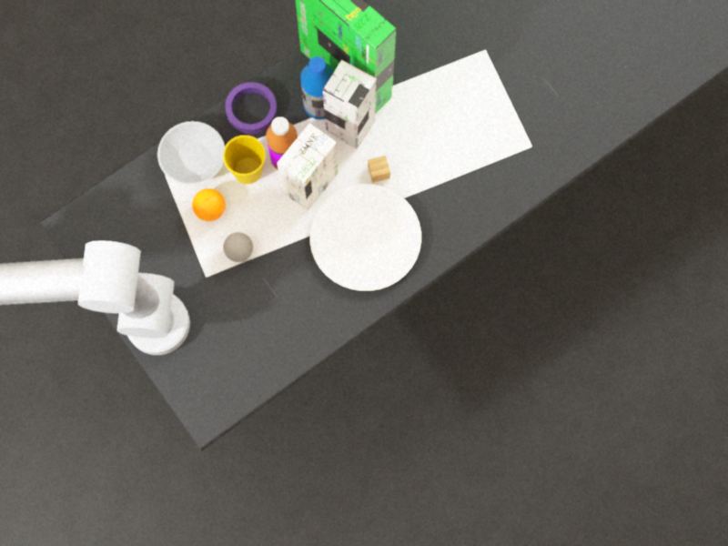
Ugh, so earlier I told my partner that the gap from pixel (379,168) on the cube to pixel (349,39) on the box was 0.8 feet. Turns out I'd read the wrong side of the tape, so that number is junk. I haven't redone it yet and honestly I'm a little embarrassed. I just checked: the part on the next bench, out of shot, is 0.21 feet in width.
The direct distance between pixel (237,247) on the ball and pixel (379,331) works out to 2.5 feet.
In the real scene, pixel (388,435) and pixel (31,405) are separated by 2.8 feet, point to point.
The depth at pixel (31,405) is 9.9 feet.
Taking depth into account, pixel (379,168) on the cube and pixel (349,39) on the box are 0.9 feet apart.
